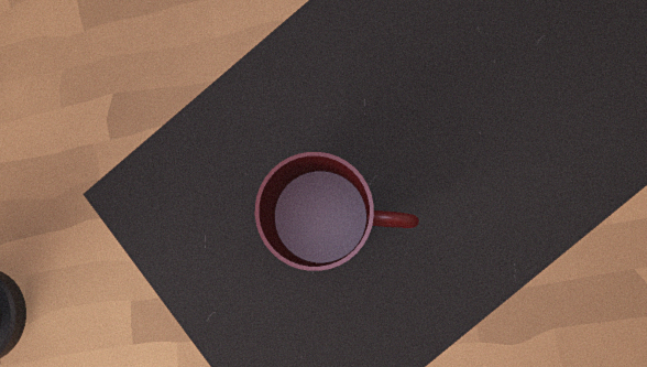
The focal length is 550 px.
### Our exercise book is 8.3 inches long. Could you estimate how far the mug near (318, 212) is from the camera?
20 inches

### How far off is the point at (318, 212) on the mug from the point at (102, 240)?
8 inches

